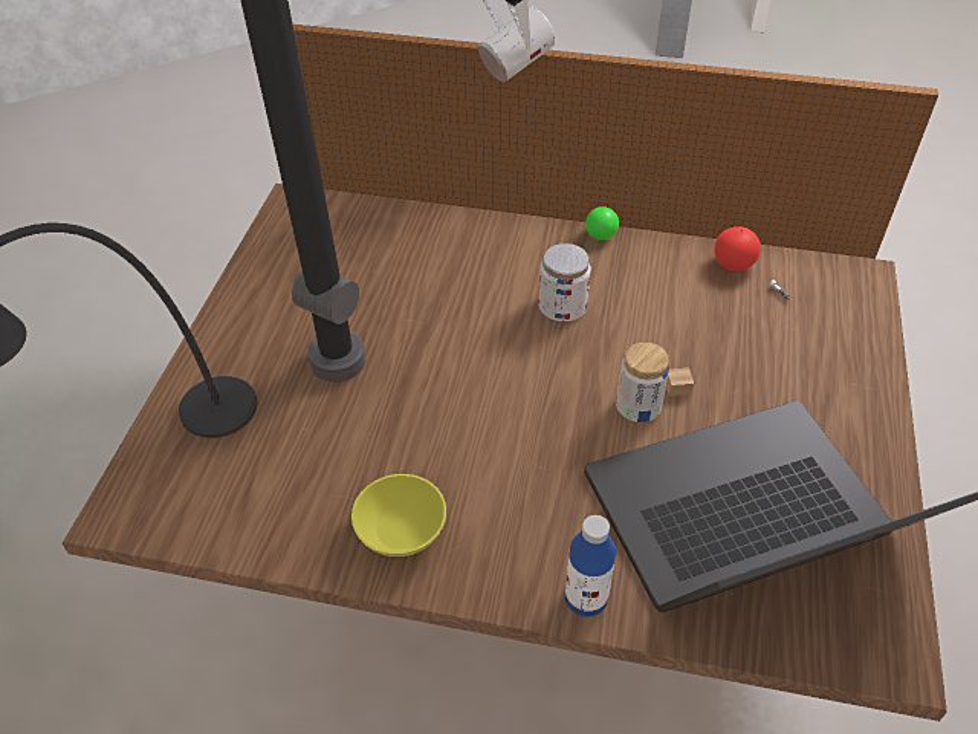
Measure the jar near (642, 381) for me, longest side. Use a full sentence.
Along its longest axis, the jar near (642, 381) measures 12 centimeters.
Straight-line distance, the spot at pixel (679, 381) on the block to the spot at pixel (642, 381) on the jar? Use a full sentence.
As the crow flies, the spot at pixel (679, 381) on the block to the spot at pixel (642, 381) on the jar is 11 centimeters.
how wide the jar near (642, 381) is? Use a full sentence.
The jar near (642, 381) has a width of 6 centimeters.
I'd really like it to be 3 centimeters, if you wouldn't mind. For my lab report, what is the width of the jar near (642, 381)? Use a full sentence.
The true width of the jar near (642, 381) is 6 centimeters.
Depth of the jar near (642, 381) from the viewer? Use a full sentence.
The range from the camera to the jar near (642, 381) is 131 centimeters.
